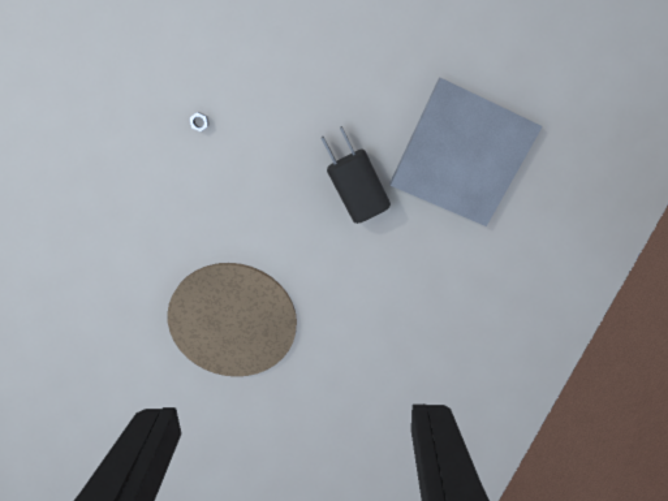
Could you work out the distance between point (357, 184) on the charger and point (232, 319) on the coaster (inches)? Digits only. 5.3
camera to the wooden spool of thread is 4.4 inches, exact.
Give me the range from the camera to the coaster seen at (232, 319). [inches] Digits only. 14.3
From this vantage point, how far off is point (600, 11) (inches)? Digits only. 11.5
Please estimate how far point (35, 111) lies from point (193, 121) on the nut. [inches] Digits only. 3.7
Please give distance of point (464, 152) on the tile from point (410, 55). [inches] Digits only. 2.6
